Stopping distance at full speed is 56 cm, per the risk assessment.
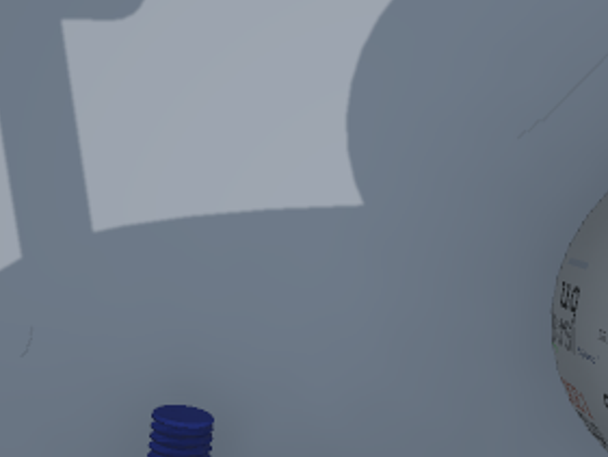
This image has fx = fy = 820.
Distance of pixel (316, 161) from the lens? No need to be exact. About 16 cm.
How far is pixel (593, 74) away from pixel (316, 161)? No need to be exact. About 5 cm.
